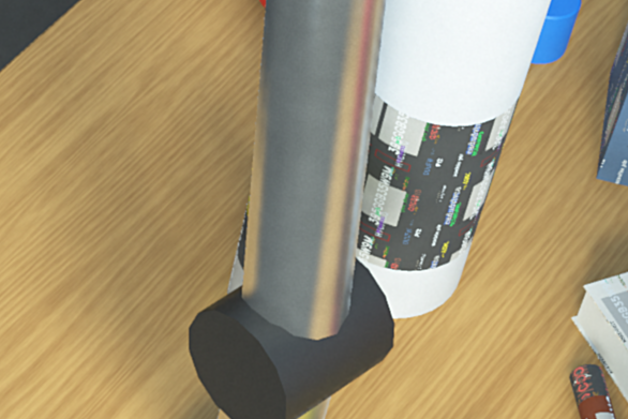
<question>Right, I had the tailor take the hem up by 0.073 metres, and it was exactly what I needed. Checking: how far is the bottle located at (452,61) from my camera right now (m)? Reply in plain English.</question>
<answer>Looks like 1.36 metres.</answer>
